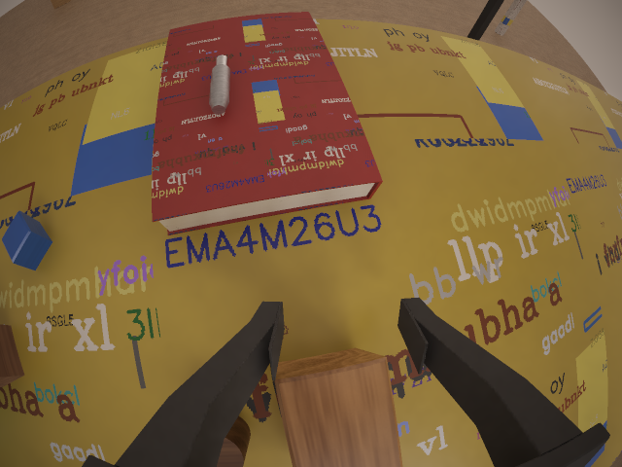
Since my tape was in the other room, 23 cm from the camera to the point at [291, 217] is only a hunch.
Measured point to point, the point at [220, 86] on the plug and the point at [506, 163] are 22.7 cm apart.
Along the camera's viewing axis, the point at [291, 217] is 16.1 cm out.
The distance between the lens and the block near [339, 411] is 8.8 cm.
